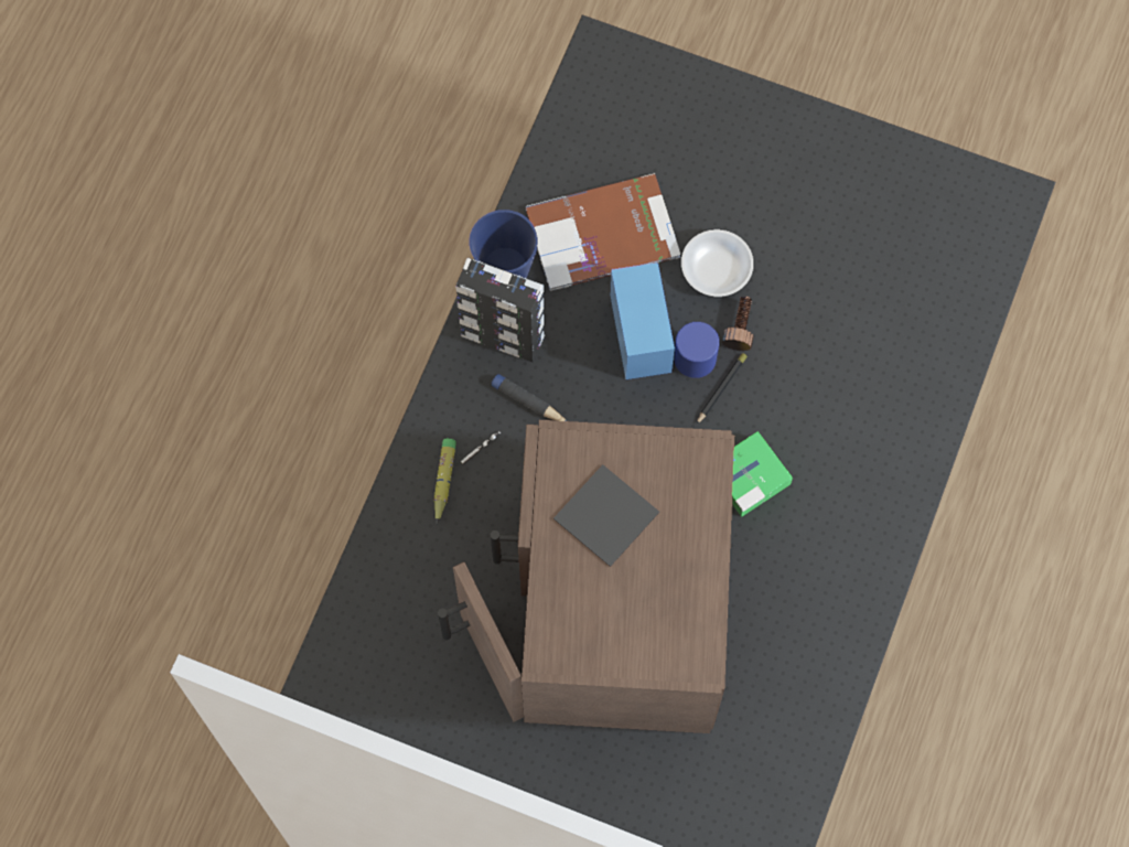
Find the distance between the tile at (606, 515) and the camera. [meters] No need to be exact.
2.7 m.

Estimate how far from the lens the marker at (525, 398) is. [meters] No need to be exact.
3 m.

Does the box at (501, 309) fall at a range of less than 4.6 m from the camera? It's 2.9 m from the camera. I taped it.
Yes.

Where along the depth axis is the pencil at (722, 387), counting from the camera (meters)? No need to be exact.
3 m.

